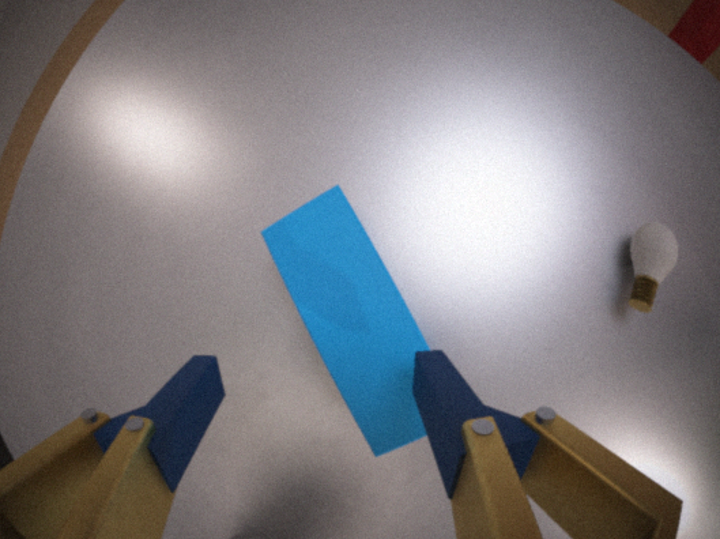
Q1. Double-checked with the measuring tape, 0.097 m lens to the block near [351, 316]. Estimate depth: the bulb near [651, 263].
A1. 0.085 m

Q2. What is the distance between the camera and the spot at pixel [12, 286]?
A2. 0.175 m

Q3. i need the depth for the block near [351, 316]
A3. 0.097 m

